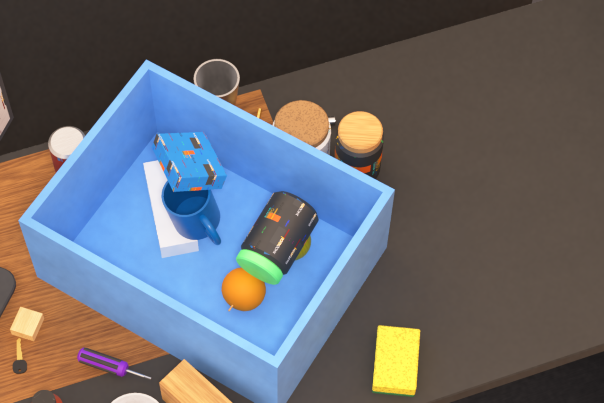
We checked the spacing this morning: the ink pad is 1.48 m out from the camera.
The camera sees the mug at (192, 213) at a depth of 2.06 m.
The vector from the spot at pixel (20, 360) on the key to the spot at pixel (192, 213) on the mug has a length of 0.32 m.
